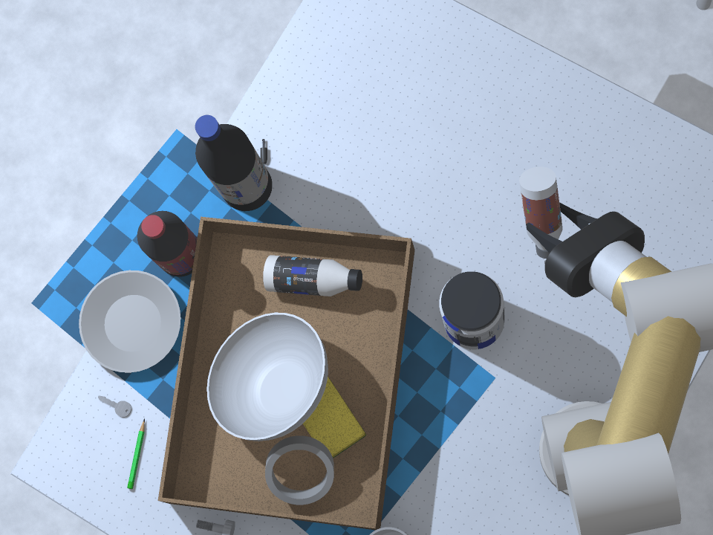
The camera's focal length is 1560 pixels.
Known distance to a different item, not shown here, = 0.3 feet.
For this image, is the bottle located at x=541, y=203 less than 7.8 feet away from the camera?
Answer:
yes
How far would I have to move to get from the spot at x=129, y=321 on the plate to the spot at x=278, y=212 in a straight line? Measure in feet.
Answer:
0.9 feet
